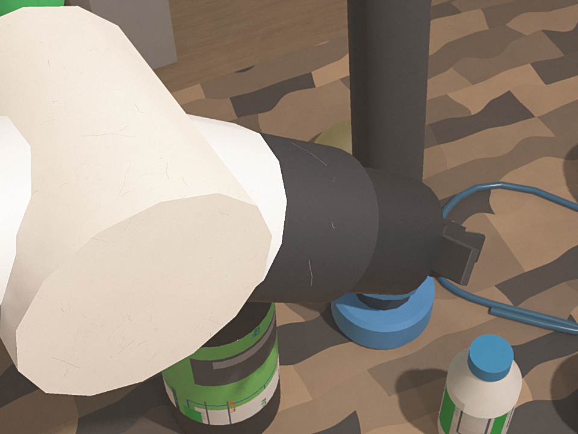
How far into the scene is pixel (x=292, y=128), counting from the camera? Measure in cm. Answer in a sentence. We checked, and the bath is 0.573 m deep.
The range from the camera to pixel (x=292, y=128) is 98.5 centimeters.
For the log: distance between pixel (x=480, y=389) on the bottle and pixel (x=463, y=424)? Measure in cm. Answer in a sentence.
The vector from pixel (x=480, y=389) on the bottle to pixel (x=463, y=424) has a length of 4.4 centimeters.
